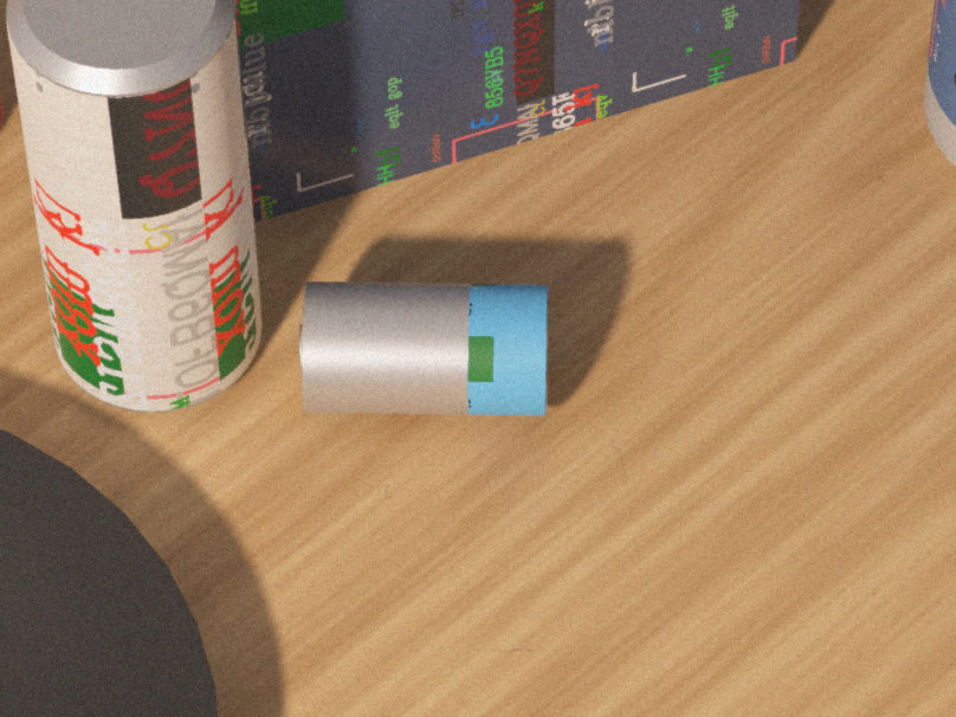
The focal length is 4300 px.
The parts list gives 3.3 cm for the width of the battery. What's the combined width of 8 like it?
26.4 cm

